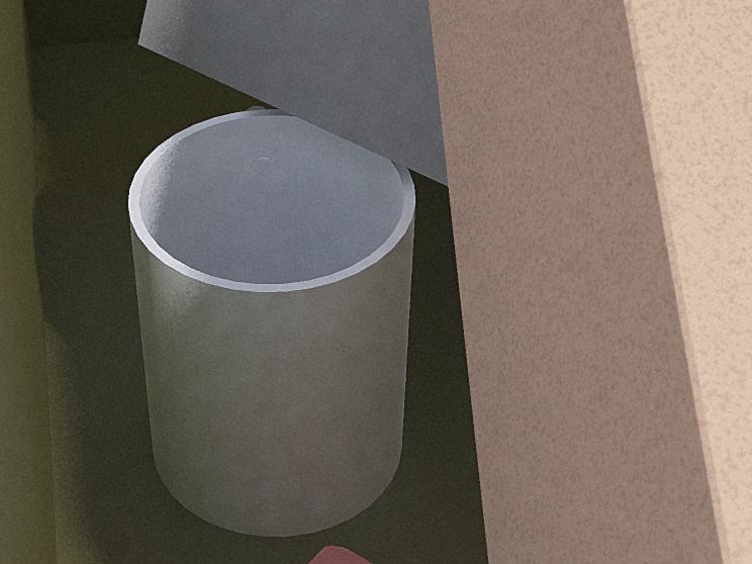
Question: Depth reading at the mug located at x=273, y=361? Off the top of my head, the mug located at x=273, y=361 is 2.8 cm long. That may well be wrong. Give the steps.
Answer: Physical span: about 12.5 cm
Opposite edges: (271, 109), (271, 536)
Span in pixels = 536 - 109 = 427 px
Focal length: about 1690 px
Depth = focal length * physical span / span in pixels = 1690 * 12.5 / 427 = 49.5 cm
